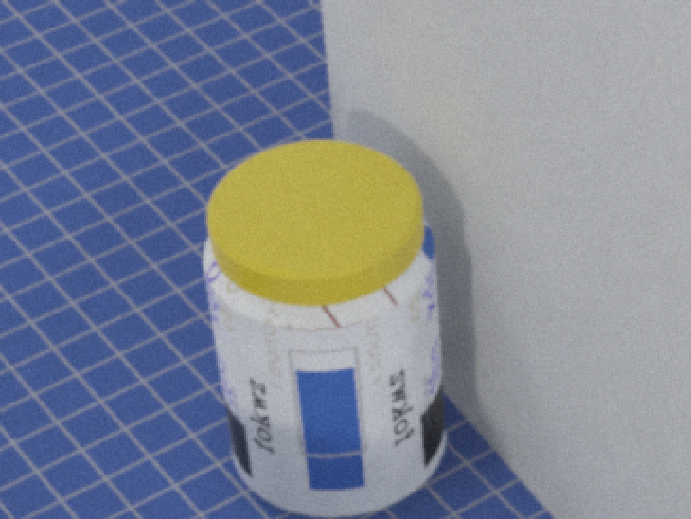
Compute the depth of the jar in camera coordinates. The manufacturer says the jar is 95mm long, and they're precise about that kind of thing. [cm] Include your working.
Physical size ≈ 9.5 cm (from the question)
Opposite edges: (312, 140), (335, 516)
Size in the image = sqrt((335 - 312)^2 + (516 - 140)^2) = 377 px
Focal length ≈ 2450 px
Depth = focal length * physical size / size in the image = 2450 * 9.5 / 377 = 61.7 cm
